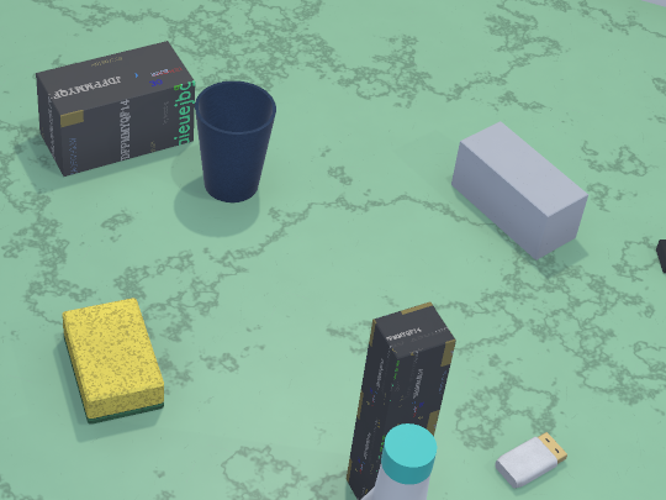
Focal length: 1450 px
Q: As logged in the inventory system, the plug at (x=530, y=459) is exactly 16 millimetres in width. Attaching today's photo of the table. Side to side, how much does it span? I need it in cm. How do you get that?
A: True span ≈ 1.6 cm (given)
No estimate is needed, so the answer is 1.6 cm.
